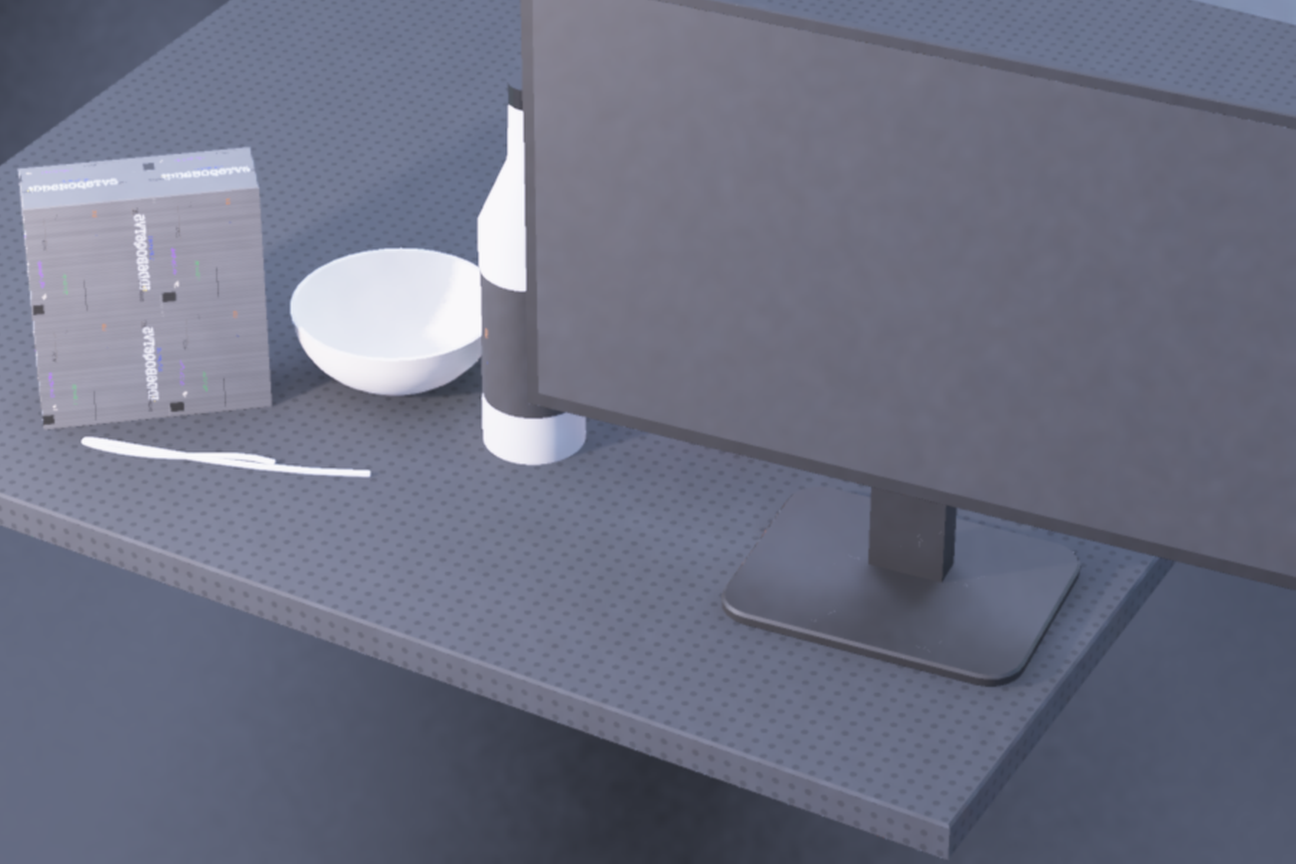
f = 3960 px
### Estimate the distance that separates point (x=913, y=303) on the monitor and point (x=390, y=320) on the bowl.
0.55 m

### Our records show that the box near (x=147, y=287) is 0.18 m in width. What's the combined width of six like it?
1.08 m

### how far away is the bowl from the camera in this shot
3.21 m

